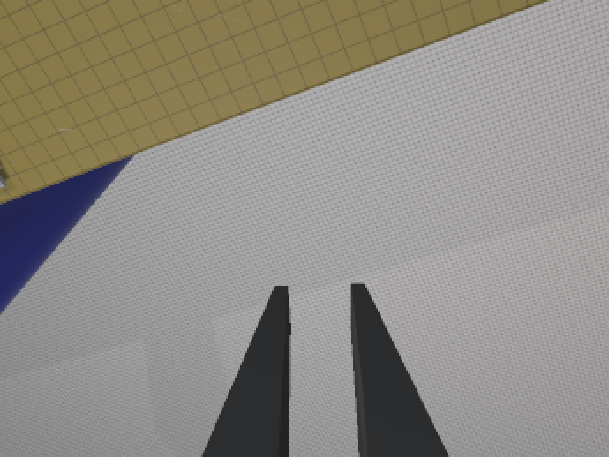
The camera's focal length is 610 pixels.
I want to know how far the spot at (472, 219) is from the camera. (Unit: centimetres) 112 centimetres
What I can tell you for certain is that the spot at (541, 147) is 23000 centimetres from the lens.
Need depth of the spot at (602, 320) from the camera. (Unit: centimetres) 120.7 centimetres
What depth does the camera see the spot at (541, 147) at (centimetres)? That 23000 centimetres doesn't fit this picture. I'd estimate 103.4 centimetres.
